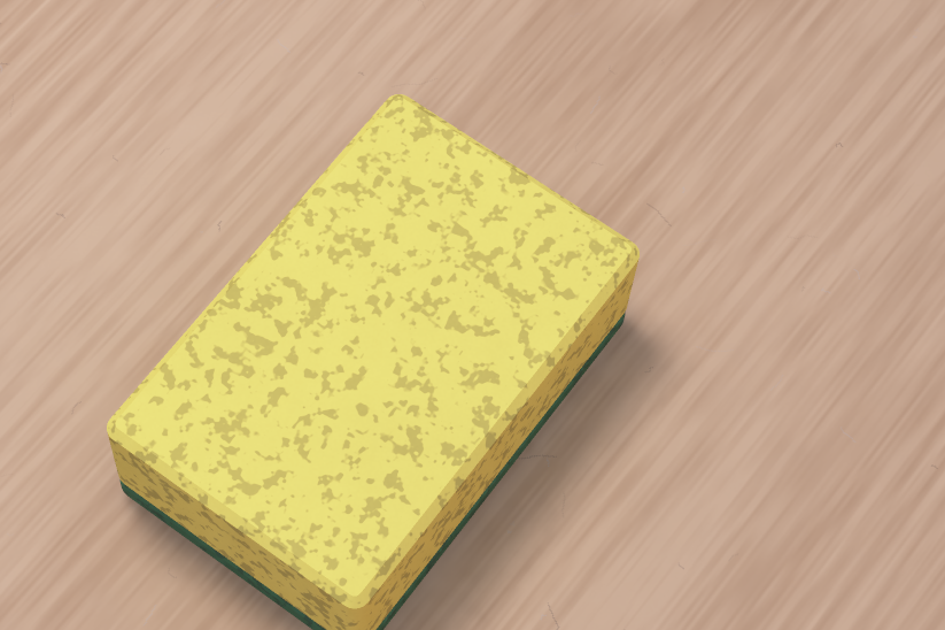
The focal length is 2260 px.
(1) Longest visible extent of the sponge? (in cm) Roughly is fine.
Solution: Roughly 11 cm.
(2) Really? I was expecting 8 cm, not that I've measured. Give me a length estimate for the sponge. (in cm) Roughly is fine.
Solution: Roughly 11 cm.
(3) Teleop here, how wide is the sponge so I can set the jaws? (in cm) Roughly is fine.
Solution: Roughly 7 cm.
